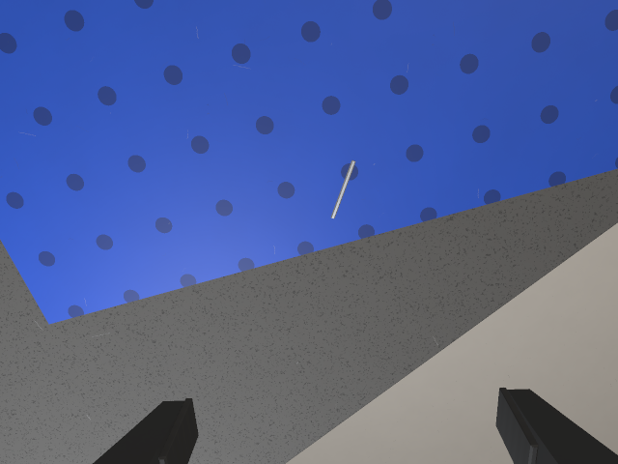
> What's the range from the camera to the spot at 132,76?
approx. 12 inches
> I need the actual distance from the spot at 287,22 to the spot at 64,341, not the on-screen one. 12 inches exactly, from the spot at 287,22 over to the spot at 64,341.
12 inches
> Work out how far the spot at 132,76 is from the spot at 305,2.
approx. 5 inches
